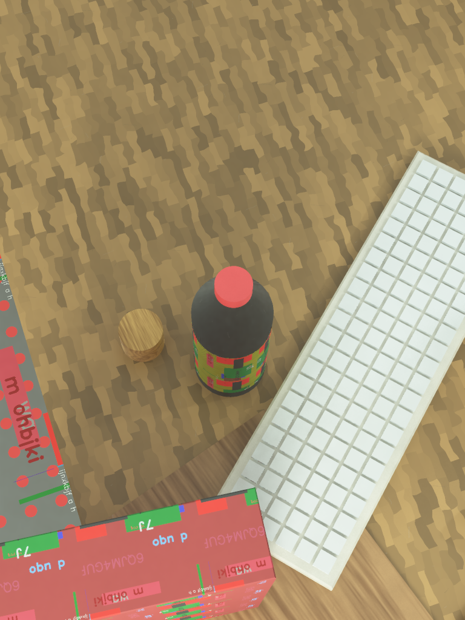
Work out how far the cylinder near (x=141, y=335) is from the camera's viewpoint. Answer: approximately 93 cm
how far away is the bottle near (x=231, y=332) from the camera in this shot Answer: approximately 79.8 cm
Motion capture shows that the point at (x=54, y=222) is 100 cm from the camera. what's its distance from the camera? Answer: 100 cm
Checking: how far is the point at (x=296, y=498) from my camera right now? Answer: approximately 89.1 cm
